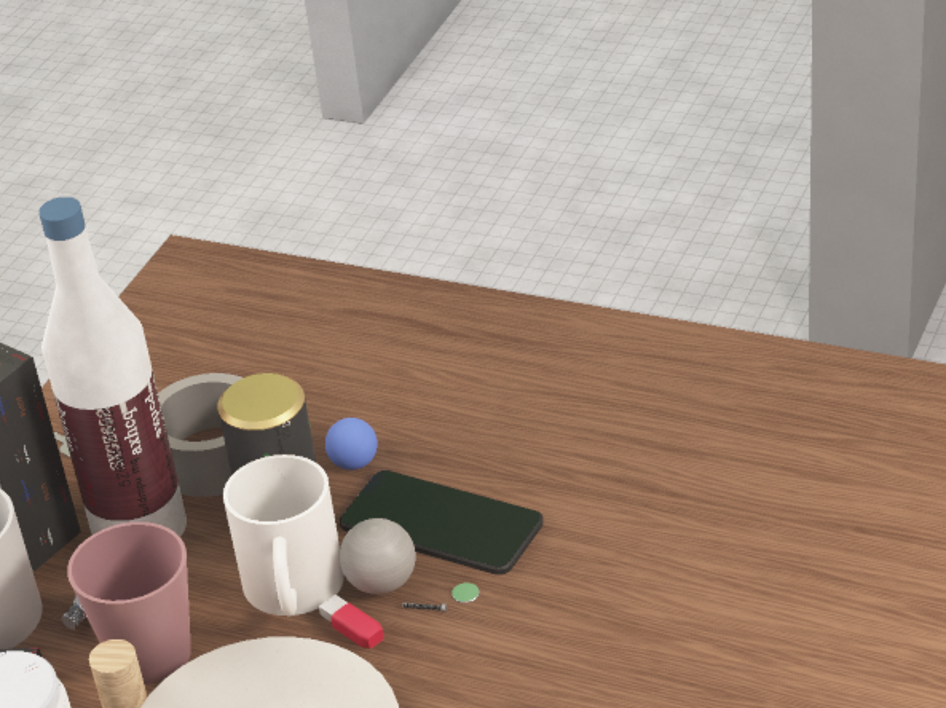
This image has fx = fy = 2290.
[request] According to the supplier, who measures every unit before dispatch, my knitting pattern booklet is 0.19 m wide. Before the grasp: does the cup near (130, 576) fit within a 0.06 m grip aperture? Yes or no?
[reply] no
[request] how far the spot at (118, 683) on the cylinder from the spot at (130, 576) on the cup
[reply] about 0.12 m
